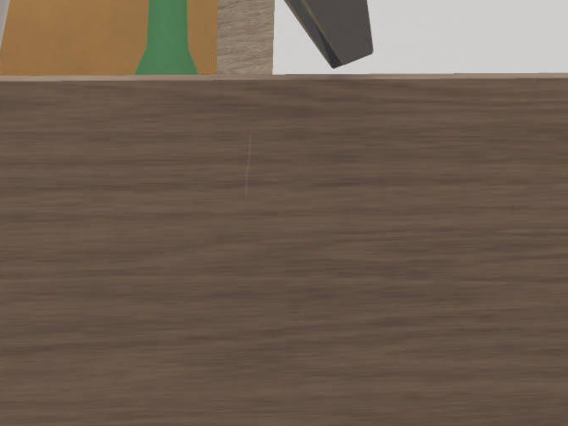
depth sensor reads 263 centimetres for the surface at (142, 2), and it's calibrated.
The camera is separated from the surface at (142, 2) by 263 centimetres.
